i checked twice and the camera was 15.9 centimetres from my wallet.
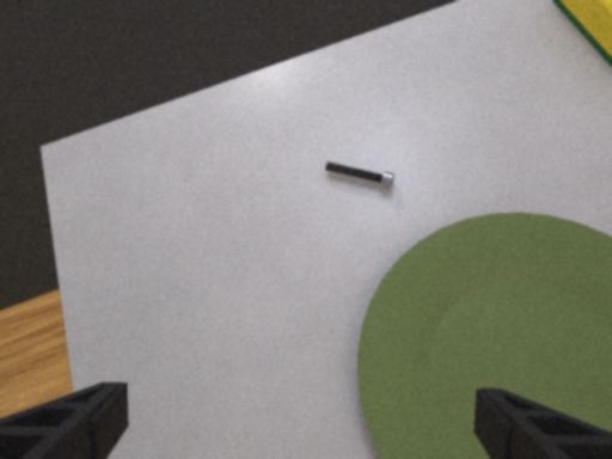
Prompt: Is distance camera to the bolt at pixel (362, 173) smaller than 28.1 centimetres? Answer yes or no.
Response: No

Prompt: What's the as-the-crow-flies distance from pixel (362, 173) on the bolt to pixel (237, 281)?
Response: Around 12.1 centimetres, point to point.

